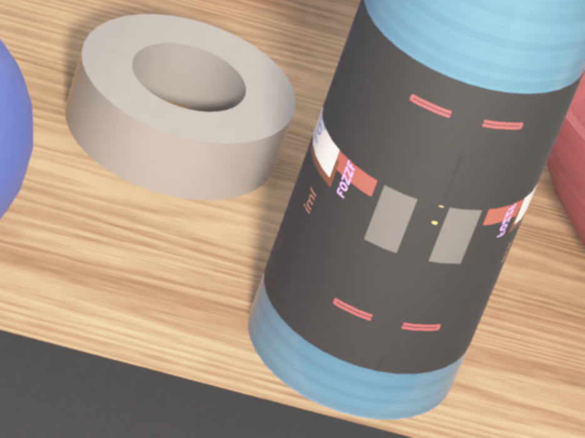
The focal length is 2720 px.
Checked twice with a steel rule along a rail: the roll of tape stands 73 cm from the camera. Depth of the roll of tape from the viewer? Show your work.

Distance from the camera ≈ 73.0 cm (from the question)
No estimate is needed, so the answer is 73.0 cm.
